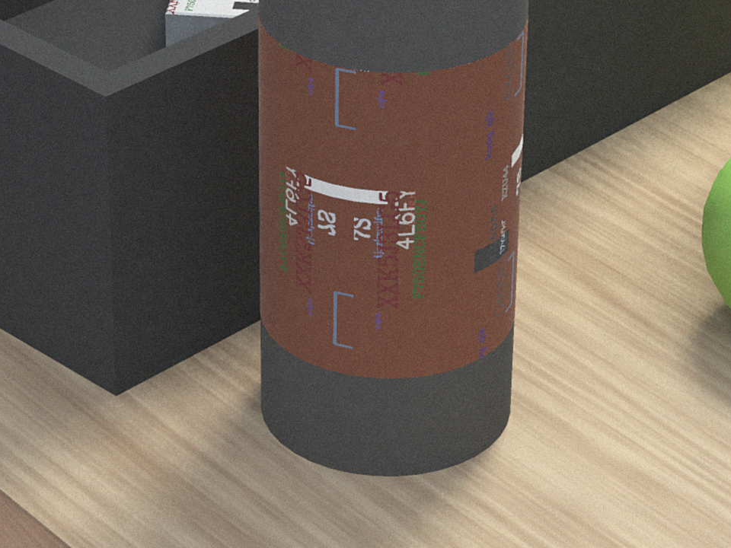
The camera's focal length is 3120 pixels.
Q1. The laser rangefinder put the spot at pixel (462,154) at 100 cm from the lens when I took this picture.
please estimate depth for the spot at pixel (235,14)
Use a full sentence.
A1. The camera depth at the spot at pixel (235,14) is 128.4 cm.

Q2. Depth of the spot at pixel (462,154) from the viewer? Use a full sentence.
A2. The camera is separated from the spot at pixel (462,154) by 100 cm.

